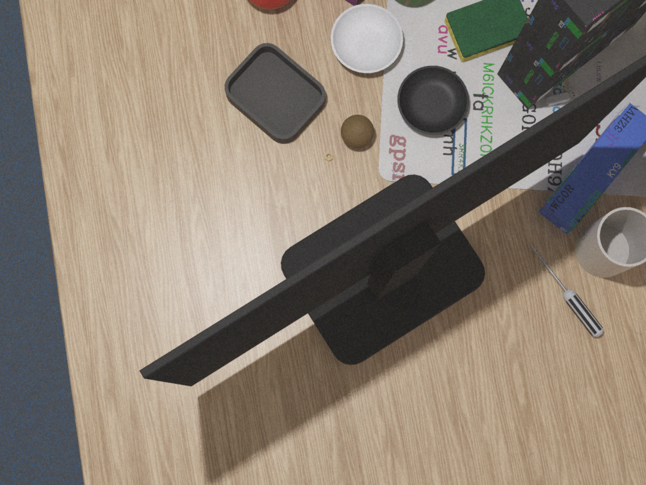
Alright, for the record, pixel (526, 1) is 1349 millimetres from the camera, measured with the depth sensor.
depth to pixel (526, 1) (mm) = 1349
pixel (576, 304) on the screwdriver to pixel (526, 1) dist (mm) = 405
